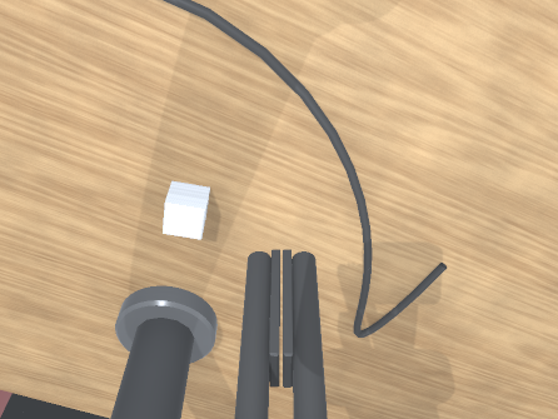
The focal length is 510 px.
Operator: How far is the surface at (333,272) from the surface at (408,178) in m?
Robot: 0.106 m.
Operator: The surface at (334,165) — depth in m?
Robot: 0.365 m.
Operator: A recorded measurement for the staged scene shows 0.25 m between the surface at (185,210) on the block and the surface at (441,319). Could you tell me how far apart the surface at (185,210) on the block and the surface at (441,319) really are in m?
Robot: 0.25 m.
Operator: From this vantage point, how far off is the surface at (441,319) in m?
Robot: 0.45 m.
